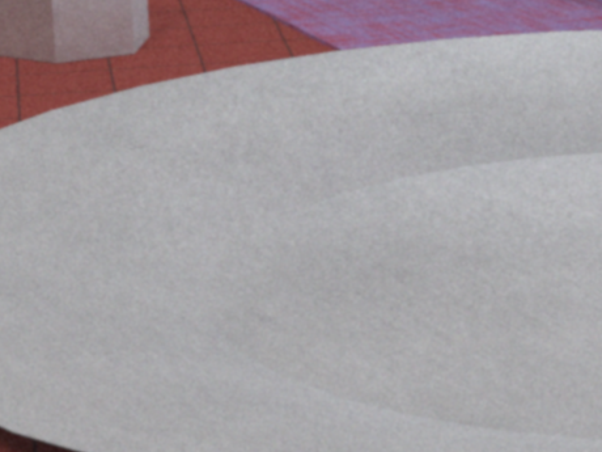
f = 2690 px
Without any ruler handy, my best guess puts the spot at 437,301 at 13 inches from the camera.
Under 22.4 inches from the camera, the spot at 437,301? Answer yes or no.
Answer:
Yes
